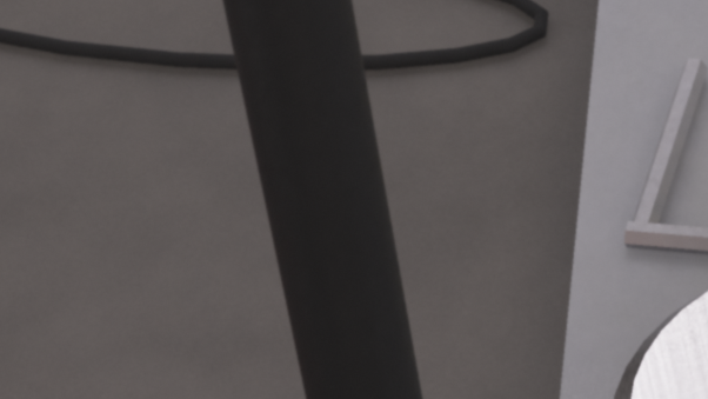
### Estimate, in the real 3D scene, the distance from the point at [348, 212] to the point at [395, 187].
Straight line: 311mm.

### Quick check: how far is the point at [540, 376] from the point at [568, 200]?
approx 52mm

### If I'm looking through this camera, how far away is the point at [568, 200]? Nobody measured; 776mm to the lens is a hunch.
The point at [568, 200] sits about 719mm away.

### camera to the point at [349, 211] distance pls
It's 419mm away.

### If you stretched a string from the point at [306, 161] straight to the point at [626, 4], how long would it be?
~343mm

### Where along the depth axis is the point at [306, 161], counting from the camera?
Close to 413mm.

